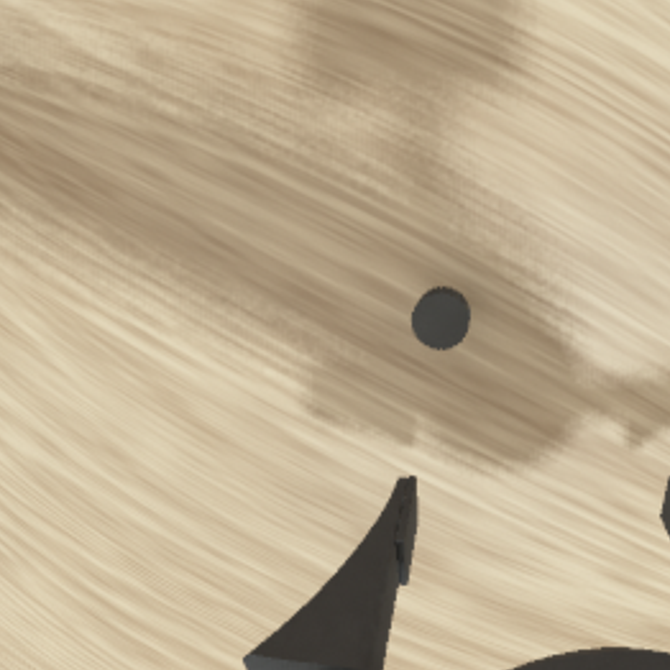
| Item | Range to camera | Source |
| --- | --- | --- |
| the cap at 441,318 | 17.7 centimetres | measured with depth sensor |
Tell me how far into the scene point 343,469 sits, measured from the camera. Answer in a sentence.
Along the camera's viewing axis, point 343,469 is 21.7 centimetres out.
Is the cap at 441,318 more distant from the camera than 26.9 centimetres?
no
